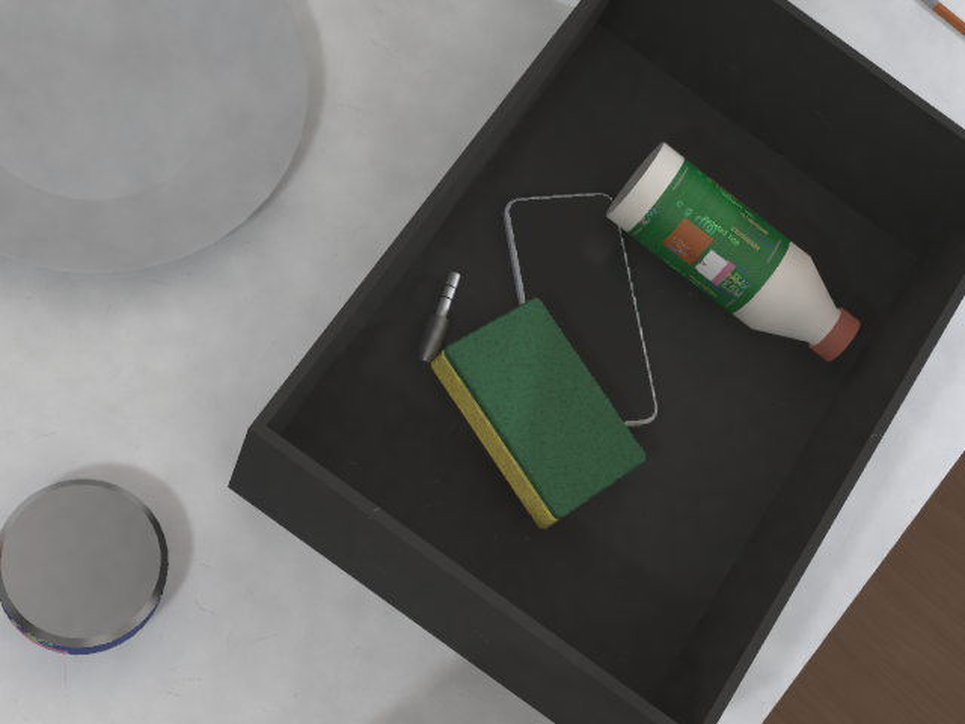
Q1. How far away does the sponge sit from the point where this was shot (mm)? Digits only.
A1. 865

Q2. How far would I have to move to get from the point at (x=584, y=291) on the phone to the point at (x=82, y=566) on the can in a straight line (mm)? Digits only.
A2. 324

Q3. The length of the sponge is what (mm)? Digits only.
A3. 109

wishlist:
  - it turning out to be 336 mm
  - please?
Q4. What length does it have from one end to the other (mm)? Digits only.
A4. 109

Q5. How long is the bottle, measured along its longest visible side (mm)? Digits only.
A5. 159

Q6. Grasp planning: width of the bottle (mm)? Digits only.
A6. 52

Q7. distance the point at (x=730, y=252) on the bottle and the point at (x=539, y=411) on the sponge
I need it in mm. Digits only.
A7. 146

